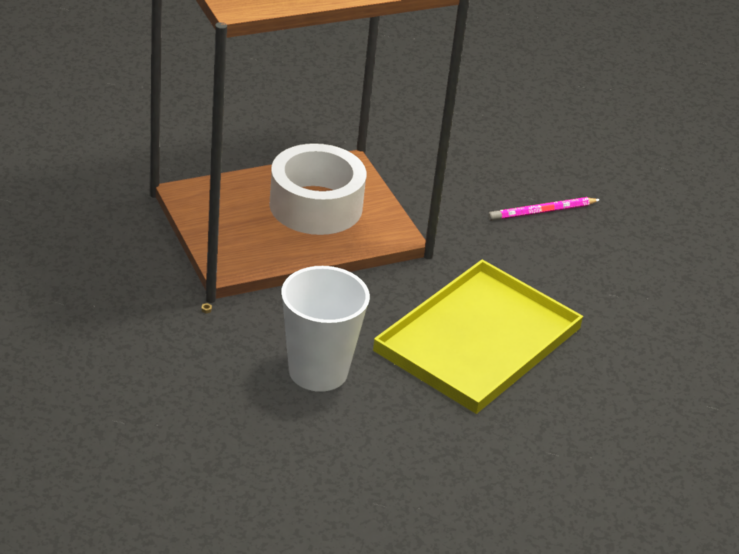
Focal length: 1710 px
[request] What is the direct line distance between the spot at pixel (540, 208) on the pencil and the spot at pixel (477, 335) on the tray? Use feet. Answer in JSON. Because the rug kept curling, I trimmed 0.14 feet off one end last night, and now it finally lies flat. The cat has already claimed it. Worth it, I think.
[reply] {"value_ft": 0.8}
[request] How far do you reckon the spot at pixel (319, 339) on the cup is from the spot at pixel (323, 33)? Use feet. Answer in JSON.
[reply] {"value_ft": 2.3}
